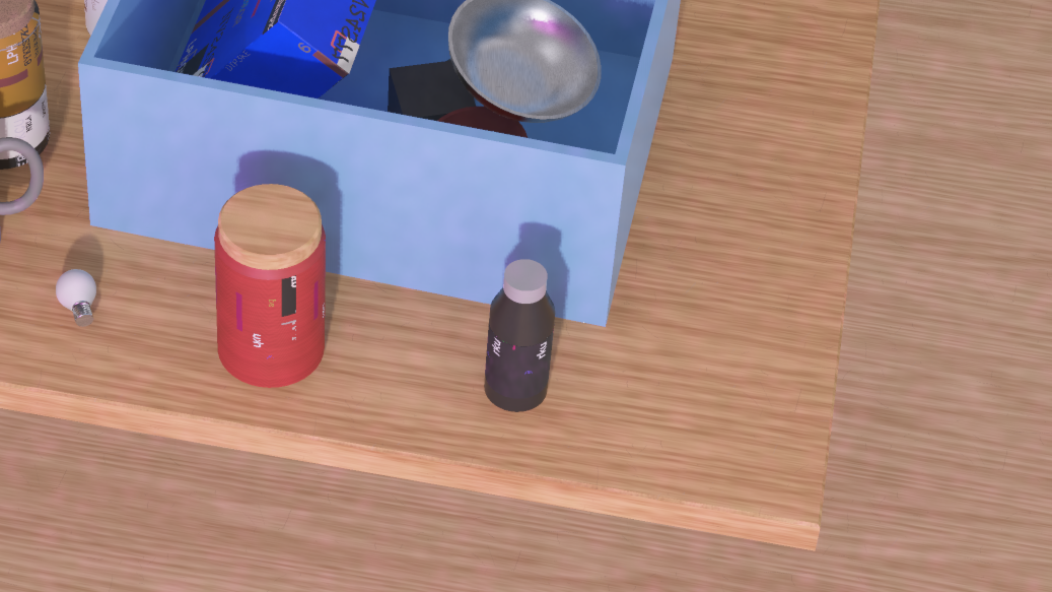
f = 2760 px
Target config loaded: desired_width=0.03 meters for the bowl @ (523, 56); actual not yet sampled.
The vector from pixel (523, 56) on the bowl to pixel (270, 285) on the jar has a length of 0.34 meters.
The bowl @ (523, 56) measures 0.12 meters across.
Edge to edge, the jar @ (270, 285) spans 0.08 meters.
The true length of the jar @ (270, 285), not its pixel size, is 0.15 meters.
